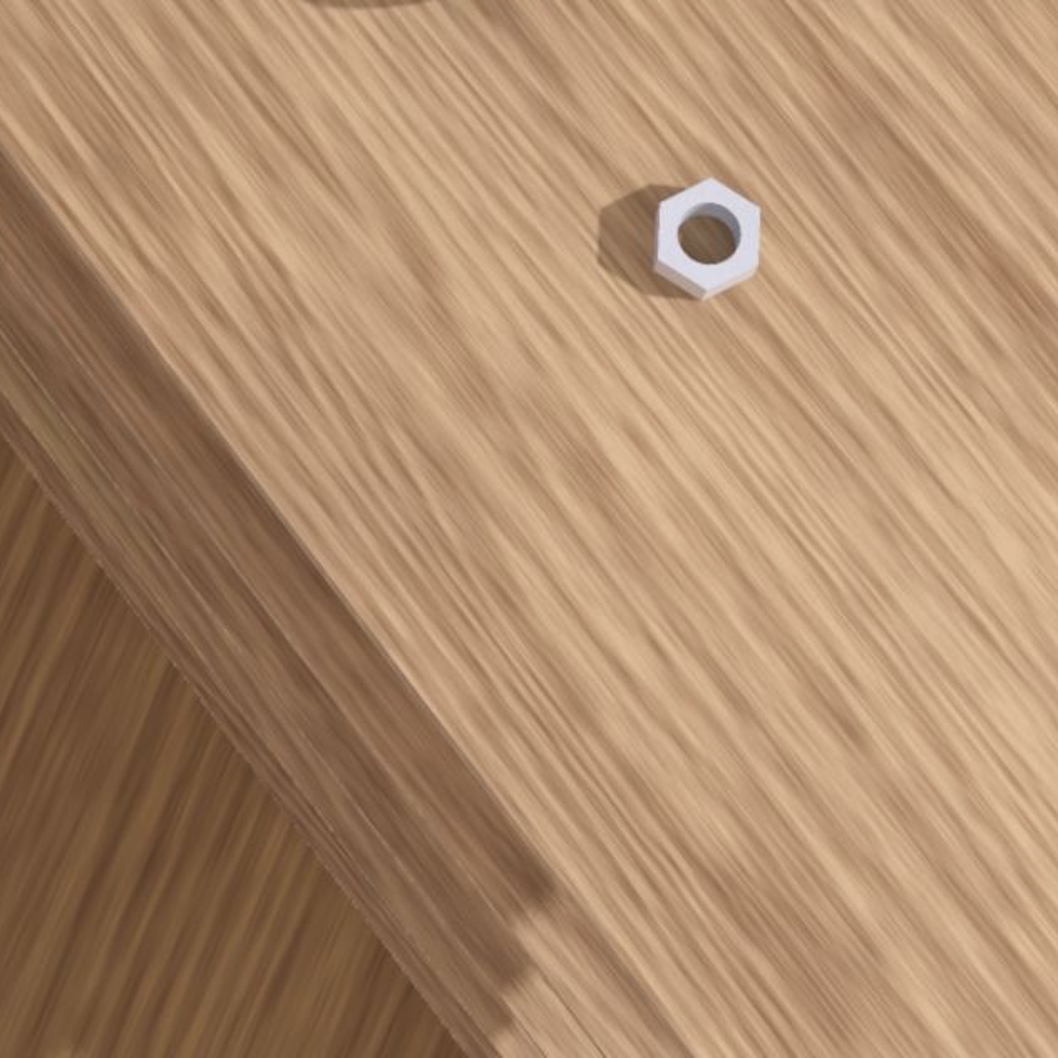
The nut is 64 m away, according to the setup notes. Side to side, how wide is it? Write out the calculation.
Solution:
64 m can't be right, so I'll go by the picture.
Depth ~ 63.9 cm
Edges: (658, 209), (753, 268)
Apparent span = sqrt((753 - 658)**2 + (268 - 209)**2) = 112 px
Focal length ~ 3990 px
True span = depth * apparent span / focal length = 63.9 * 112 / 3990 = 1.8 cm
